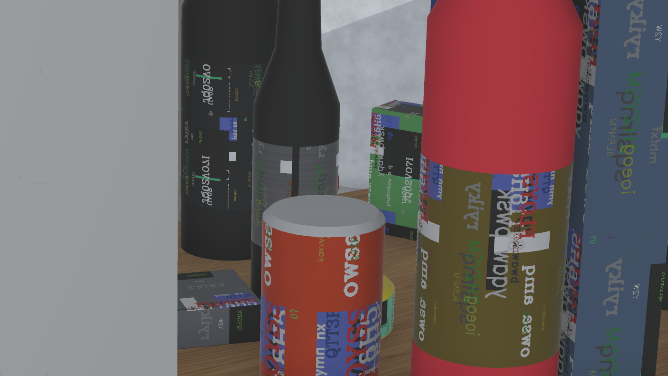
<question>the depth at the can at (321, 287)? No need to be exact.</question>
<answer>94cm</answer>
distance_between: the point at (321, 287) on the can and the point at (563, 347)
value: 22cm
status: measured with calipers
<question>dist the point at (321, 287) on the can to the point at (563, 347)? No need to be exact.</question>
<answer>22cm</answer>
